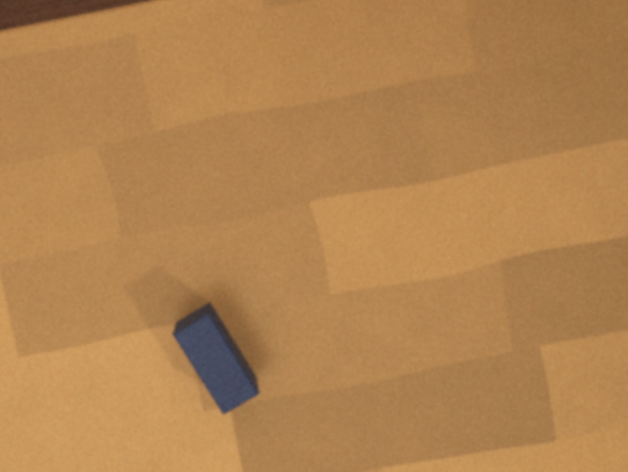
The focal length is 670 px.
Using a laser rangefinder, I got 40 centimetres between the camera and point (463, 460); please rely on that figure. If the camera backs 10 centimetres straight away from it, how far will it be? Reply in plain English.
Going by the figure you gave, it's 50 centimetres.
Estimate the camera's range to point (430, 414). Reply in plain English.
The depth of point (430, 414) is 39.4 centimetres.
